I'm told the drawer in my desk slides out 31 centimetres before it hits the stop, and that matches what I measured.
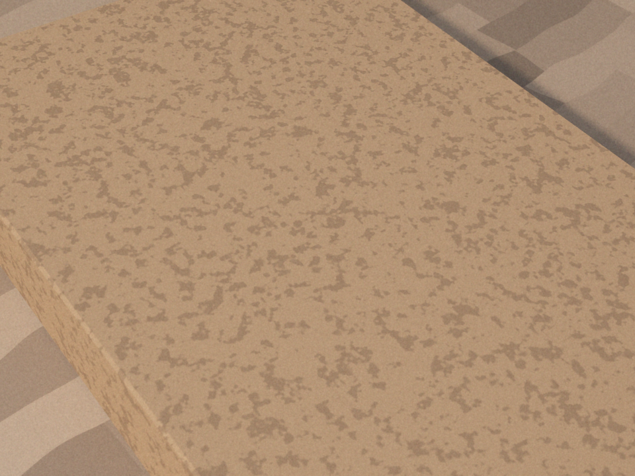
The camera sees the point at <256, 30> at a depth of 30.2 centimetres.
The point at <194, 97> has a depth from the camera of 27.8 centimetres.
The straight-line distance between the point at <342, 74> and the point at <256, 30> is 3.2 centimetres.
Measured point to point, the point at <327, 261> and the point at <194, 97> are 7 centimetres apart.
